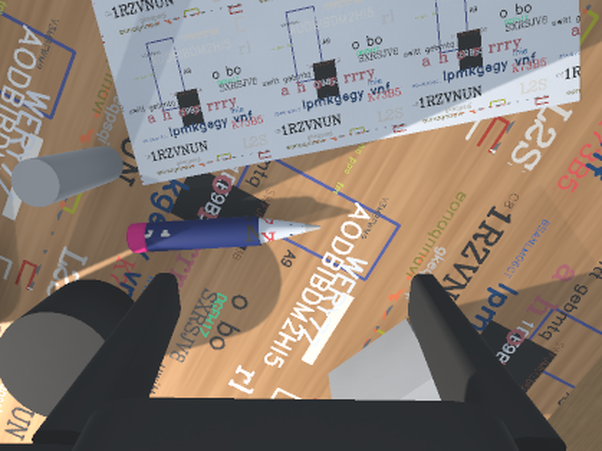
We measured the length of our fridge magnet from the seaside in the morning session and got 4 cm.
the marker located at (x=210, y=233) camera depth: 21 cm
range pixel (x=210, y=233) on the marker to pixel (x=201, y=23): 10 cm
